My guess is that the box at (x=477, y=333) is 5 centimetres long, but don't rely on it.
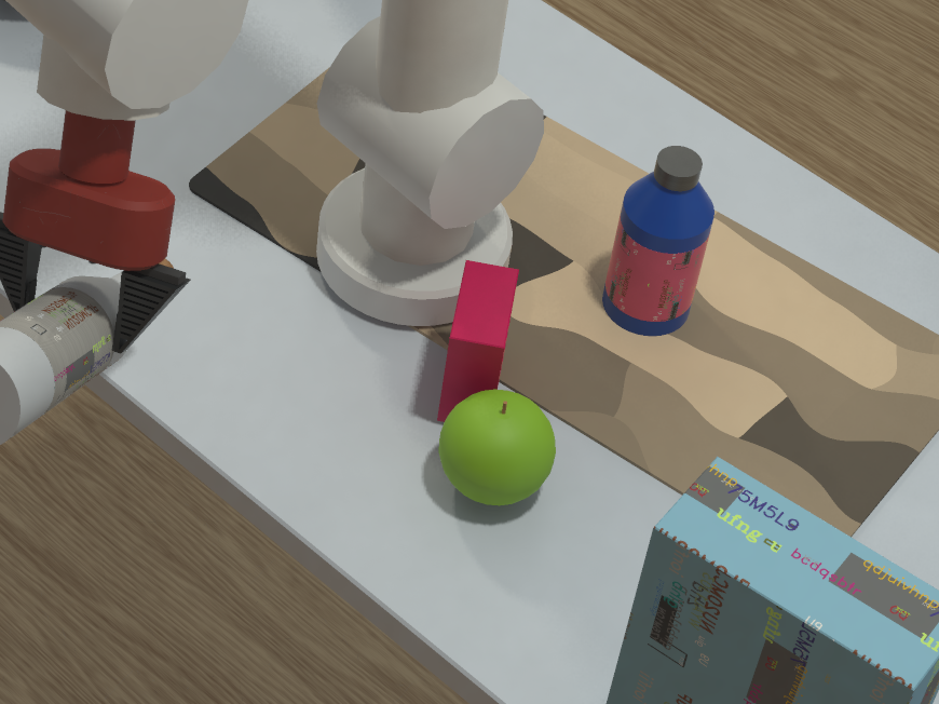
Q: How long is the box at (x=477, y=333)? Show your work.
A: Depth ≈ 156.9 cm
Endpoints: (467, 396), (491, 264)
Apparent size = sqrt((491 - 467)^2 + (396 - 264)^2) = 134 px
Focal length ≈ 2400 px
Actual size = depth * apparent size / focal length = 156.9 * 134 / 2400 = 8.8 cm
